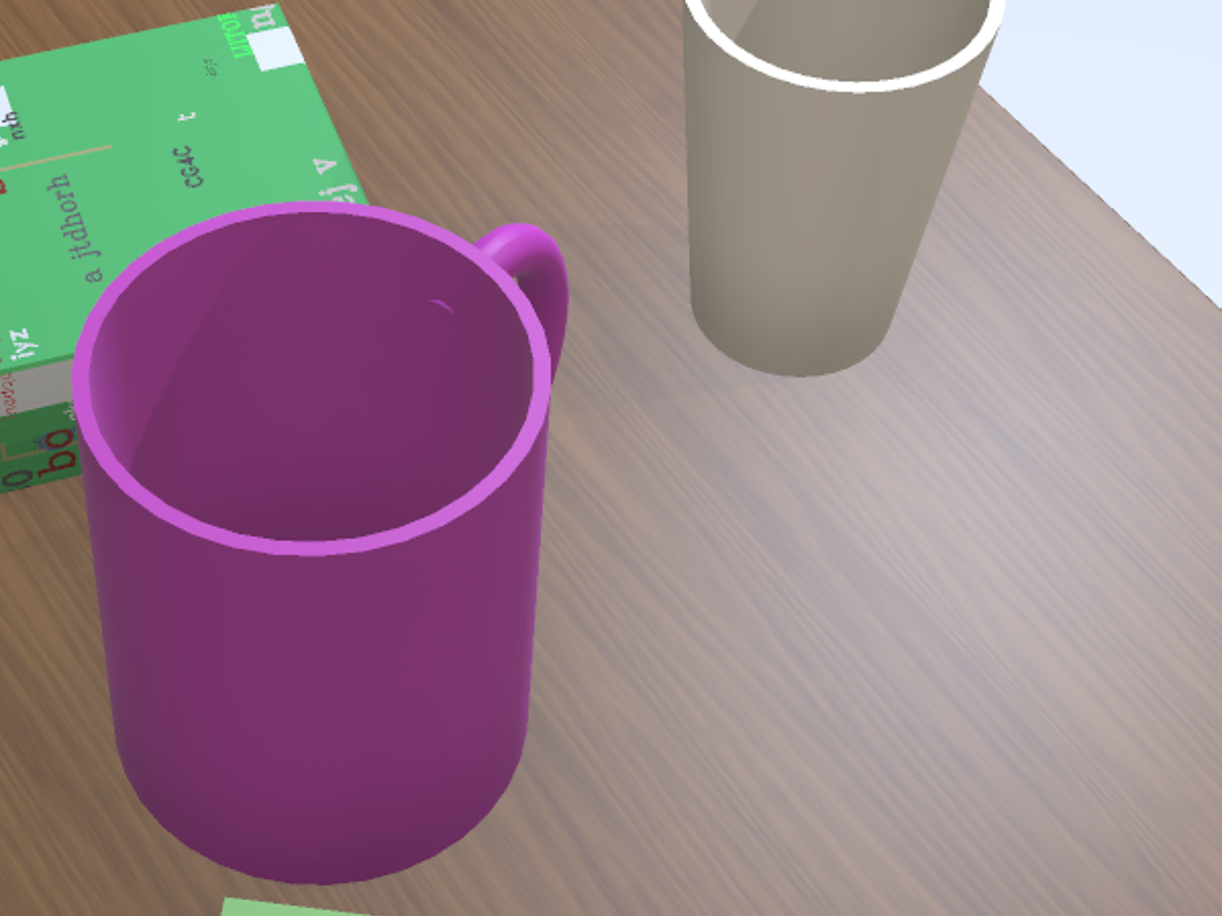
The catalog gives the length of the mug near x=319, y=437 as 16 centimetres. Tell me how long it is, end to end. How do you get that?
True size ≈ 16.0 cm, as given
No estimate is needed, so the answer is 16.0 cm.
